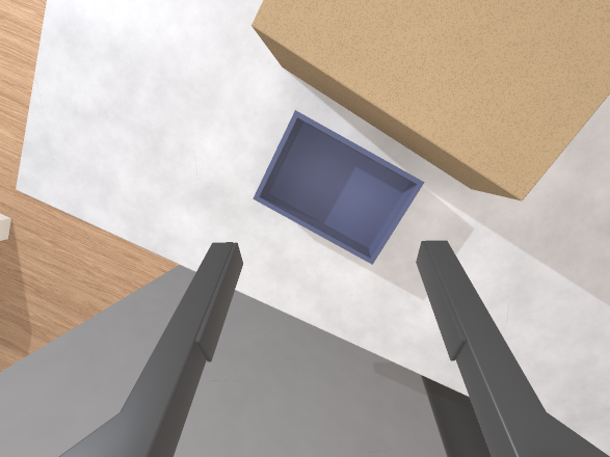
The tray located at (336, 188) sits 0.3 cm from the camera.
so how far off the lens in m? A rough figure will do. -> 0.3 cm can't be right. It looks like about 0.3 metres.
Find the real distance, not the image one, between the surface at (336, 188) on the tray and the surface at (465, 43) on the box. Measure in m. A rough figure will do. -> approximately 0.17 metres
